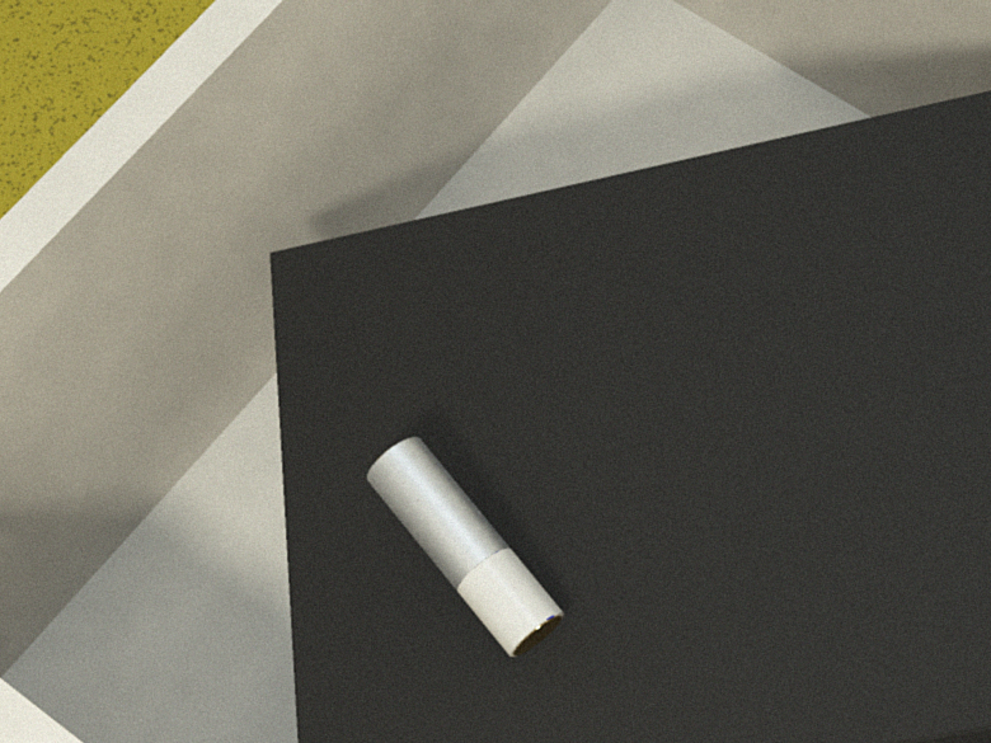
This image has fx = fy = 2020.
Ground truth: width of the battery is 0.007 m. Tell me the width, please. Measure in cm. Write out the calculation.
Physical size = 0.7 cm (from the question)
No estimate is needed, so the answer is 0.7 cm.
